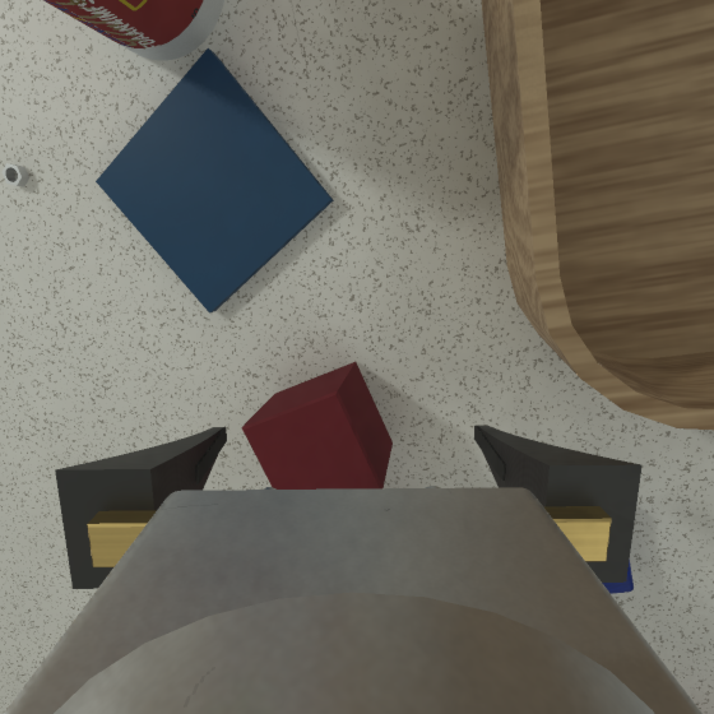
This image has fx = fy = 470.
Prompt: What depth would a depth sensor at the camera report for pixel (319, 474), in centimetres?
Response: approximately 20 cm

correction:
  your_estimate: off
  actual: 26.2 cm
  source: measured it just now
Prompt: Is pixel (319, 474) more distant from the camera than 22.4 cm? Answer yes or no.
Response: yes

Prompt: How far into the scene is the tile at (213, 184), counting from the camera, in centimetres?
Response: approximately 28.3 cm

